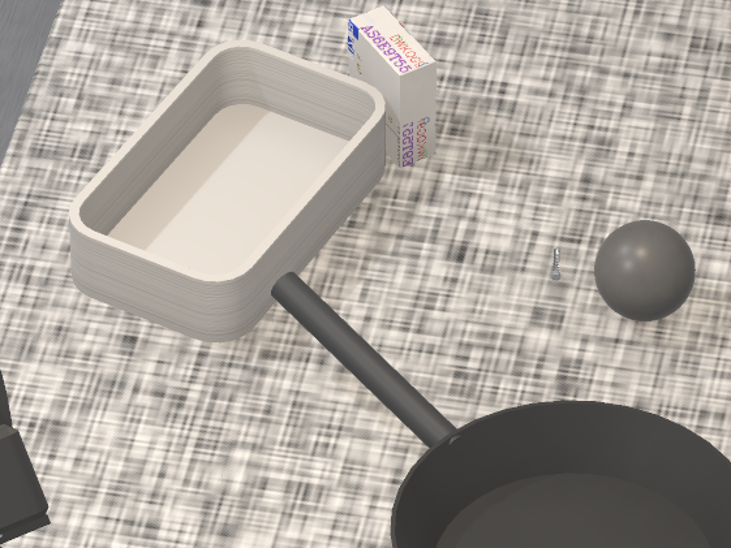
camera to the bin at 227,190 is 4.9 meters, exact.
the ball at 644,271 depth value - 4.76 meters.
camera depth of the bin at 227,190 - 4.9 meters.
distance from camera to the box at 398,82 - 4.87 meters.
